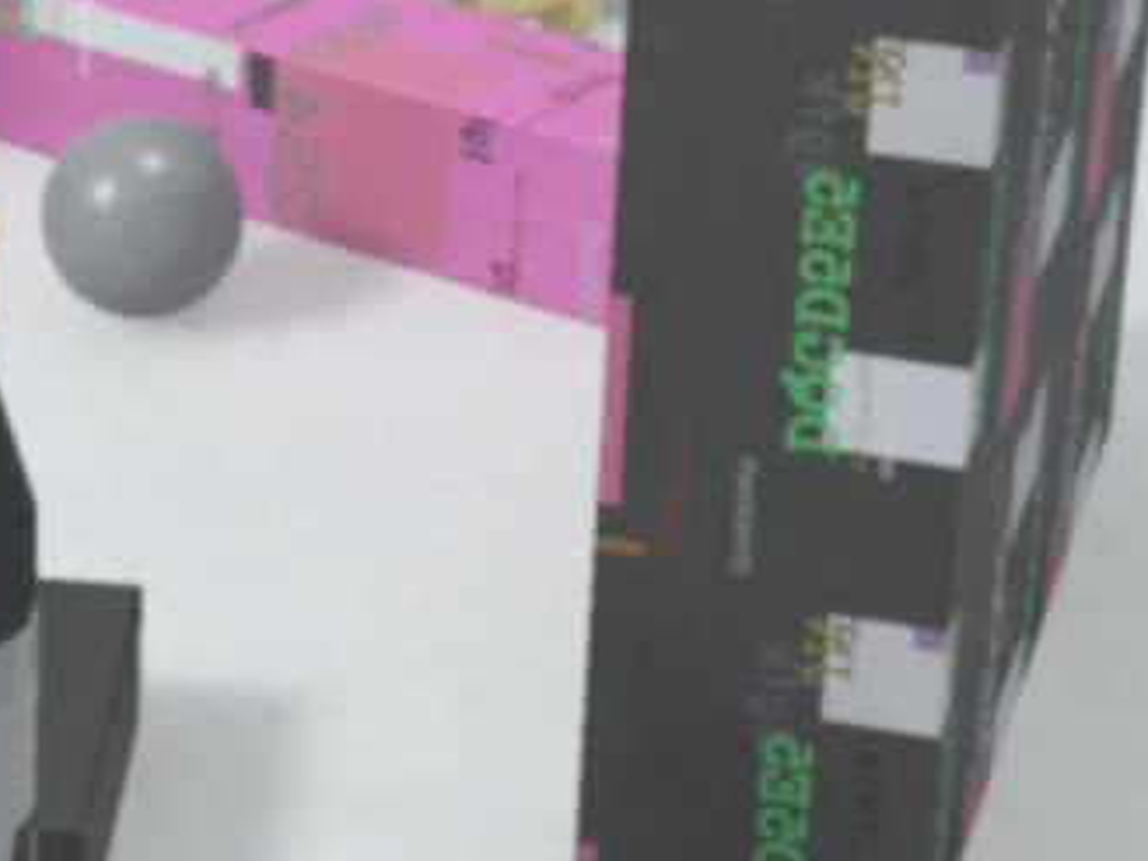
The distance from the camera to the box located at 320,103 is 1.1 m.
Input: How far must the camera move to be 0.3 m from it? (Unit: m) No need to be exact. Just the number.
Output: 0.8
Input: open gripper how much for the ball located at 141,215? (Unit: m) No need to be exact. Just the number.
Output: 0.04
